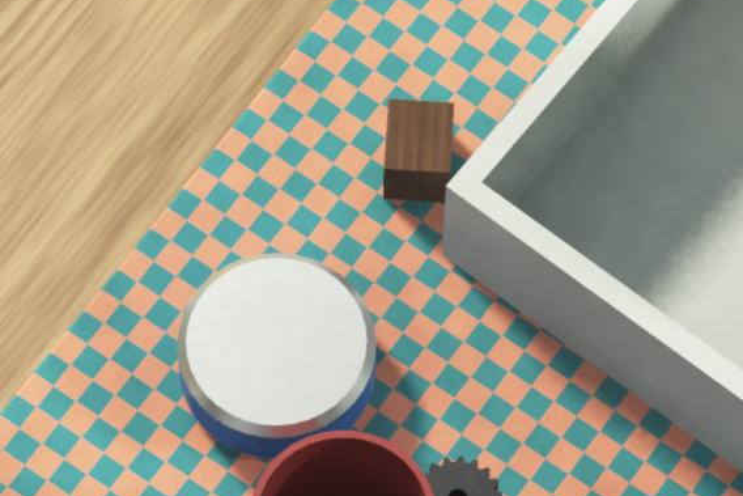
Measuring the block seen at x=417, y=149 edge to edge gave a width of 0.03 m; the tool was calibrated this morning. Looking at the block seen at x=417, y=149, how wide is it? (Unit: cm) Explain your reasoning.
Physical size = 3.0 cm (as stated)
There's nothing to calculate: the width is 3.0 cm.
